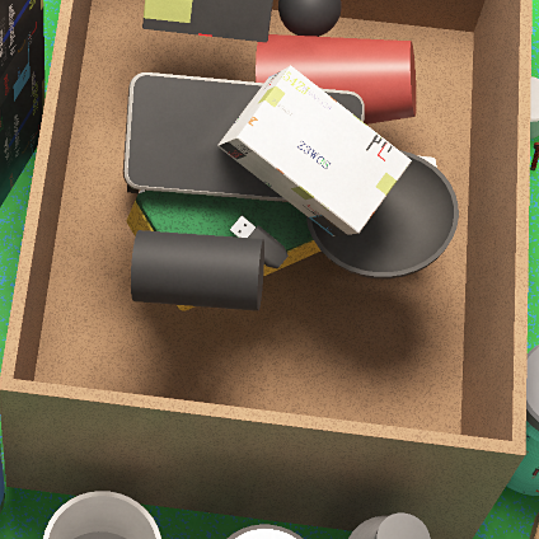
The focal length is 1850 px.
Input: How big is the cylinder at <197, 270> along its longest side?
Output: 3.1 in.
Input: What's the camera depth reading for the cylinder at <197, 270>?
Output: 43.4 in.
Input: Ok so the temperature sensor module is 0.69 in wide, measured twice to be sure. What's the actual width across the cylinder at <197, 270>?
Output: 1.7 in.
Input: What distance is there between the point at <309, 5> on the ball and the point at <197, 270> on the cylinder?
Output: 9.2 in.
